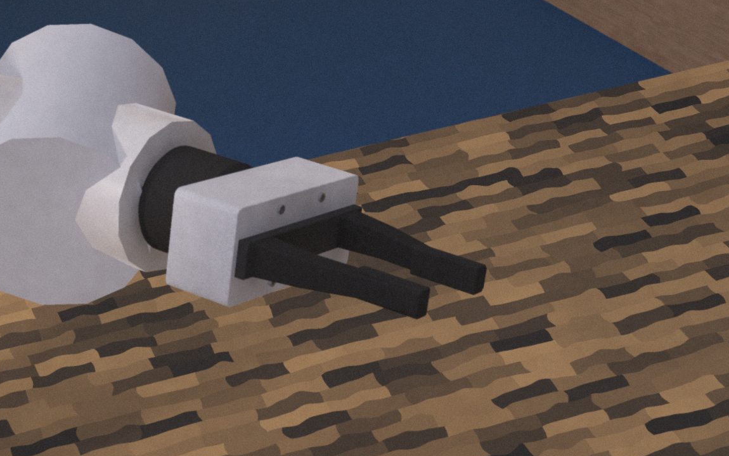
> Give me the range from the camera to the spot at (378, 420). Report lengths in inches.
43.8 in
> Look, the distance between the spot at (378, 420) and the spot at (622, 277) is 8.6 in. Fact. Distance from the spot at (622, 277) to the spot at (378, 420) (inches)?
8.6 in
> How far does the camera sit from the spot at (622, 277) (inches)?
48.1 in
